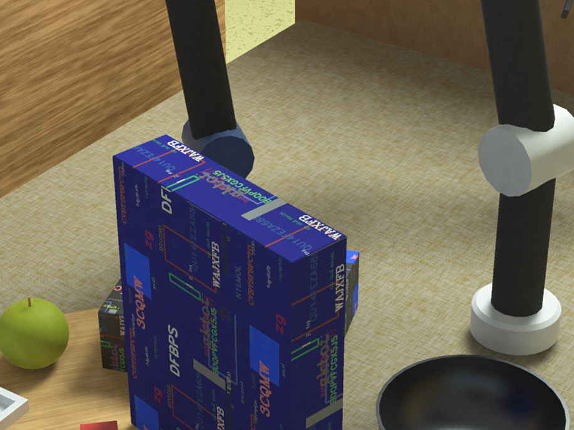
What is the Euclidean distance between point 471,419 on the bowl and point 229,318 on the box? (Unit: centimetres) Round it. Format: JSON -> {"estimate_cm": 29}
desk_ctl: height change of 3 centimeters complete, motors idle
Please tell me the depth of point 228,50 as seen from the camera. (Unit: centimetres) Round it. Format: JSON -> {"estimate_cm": 348}
